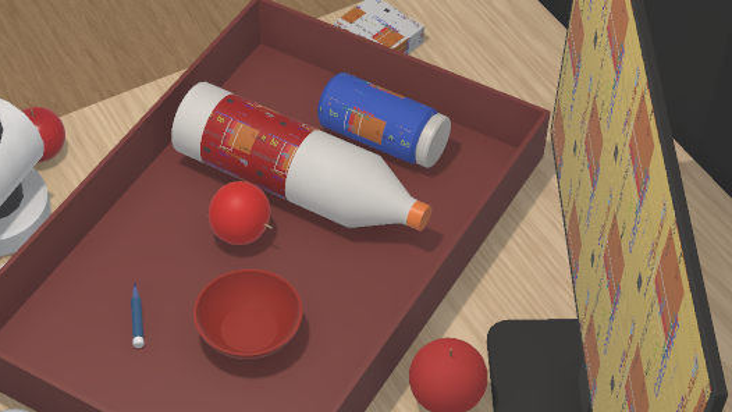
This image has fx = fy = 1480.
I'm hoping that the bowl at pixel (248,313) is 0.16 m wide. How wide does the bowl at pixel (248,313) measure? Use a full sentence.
The bowl at pixel (248,313) measures 0.12 m across.
